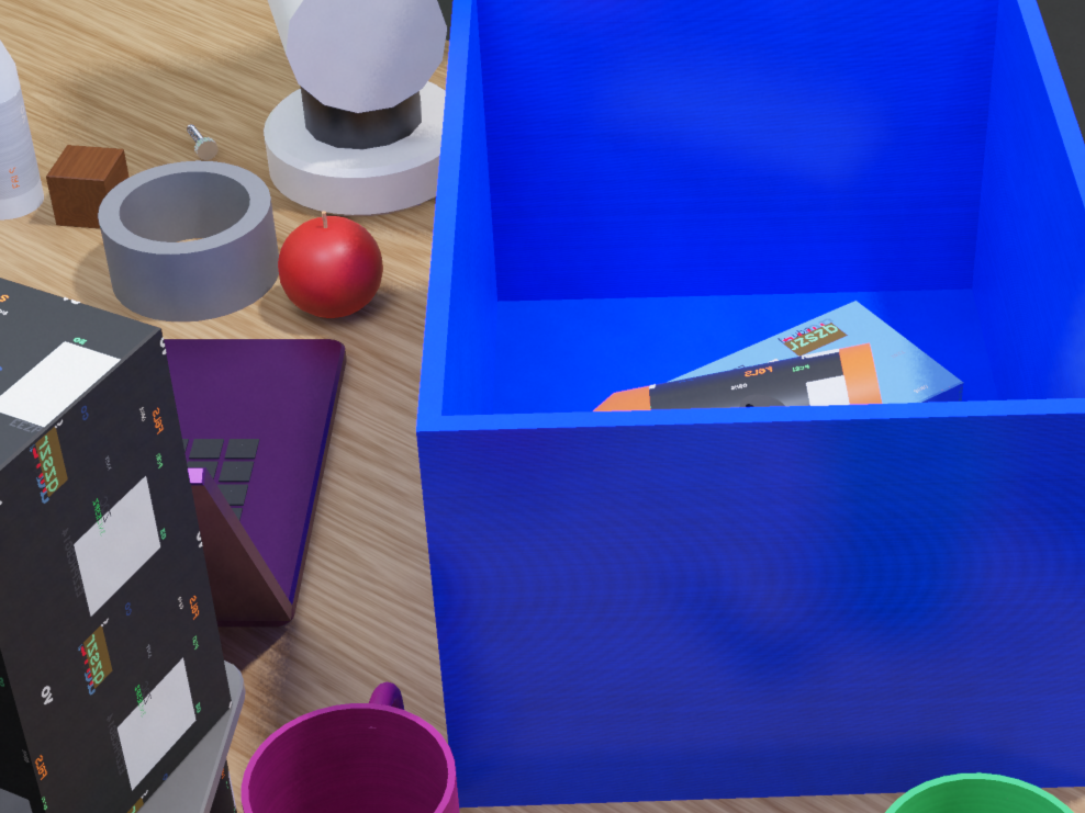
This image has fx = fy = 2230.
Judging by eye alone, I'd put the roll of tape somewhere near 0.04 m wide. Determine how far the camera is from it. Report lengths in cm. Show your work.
Real span ≈ 9.7 cm
Opposite edges: (105, 255), (273, 227)
Apparent span = √((273 - 105)² + (255 - 227)²) = 170 px
Distance = focal length × real span / apparent span = 2230 × 9.7 / 170 = 127.2 cm
